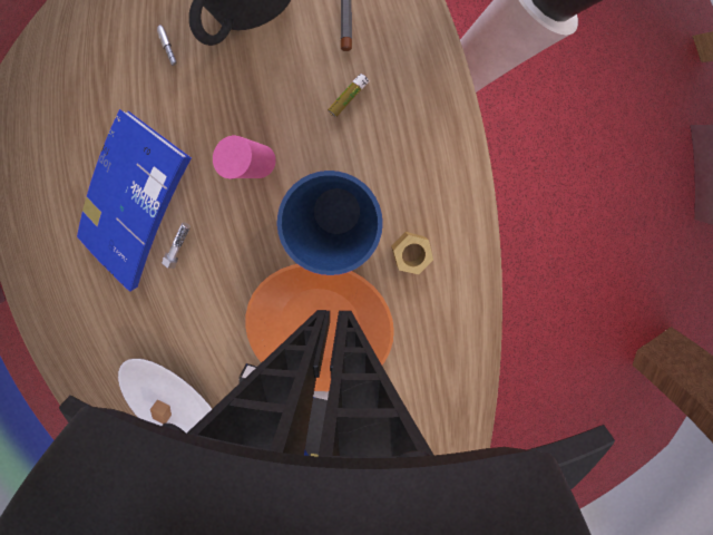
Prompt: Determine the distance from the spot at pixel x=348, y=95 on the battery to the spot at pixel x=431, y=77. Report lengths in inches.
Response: From the spot at pixel x=348, y=95 on the battery to the spot at pixel x=431, y=77 it is 3.1 inches.

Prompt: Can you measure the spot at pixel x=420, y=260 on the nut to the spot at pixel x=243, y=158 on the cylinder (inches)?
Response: As the crow flies, the spot at pixel x=420, y=260 on the nut to the spot at pixel x=243, y=158 on the cylinder is 6.7 inches.

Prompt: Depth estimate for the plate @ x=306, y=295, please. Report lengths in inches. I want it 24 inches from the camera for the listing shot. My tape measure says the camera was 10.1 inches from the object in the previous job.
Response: Along the camera's viewing axis, the plate @ x=306, y=295 is 10.5 inches out.

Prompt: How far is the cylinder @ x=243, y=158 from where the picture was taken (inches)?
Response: The z-distance from the camera to the cylinder @ x=243, y=158 is 6.8 inches.

